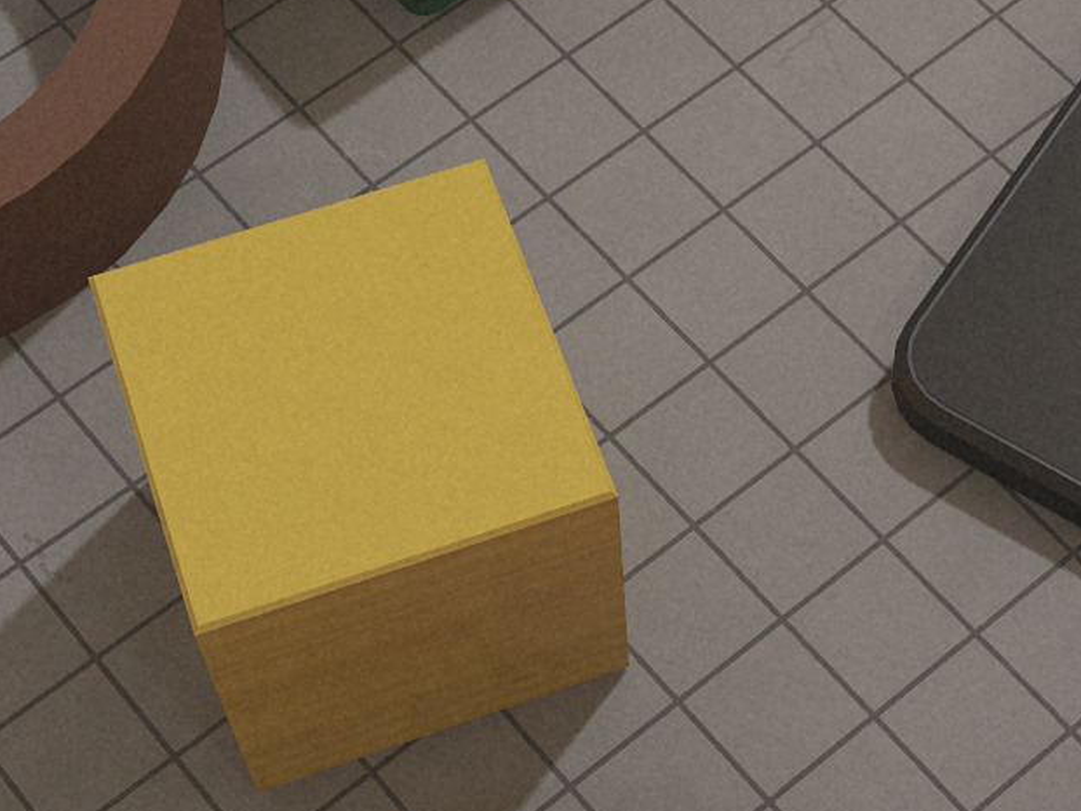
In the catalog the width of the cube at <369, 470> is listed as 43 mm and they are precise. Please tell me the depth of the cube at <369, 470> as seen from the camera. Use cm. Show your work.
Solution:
Actual size ≈ 4.3 cm (from the question)
Opposite edges: (166, 536), (583, 411)
Apparent size = sqrt((583 - 166)^2 + (536 - 411)^2) = 435 px
Focal length ≈ 2680 px
Depth = focal length * actual size / apparent size = 2680 * 4.3 / 435 = 26.5 cm
